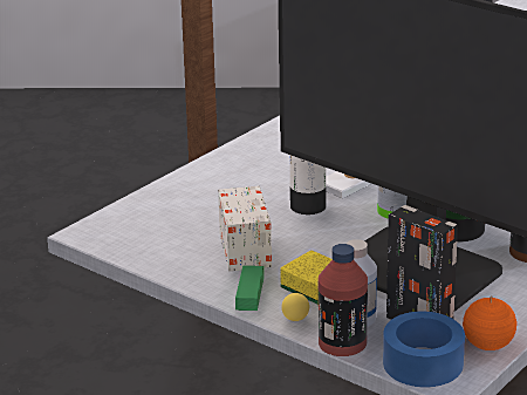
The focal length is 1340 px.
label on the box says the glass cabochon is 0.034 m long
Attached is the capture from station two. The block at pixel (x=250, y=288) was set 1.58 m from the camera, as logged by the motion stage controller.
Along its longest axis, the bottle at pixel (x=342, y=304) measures 0.13 m.
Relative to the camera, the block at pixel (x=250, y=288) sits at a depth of 1.58 m.
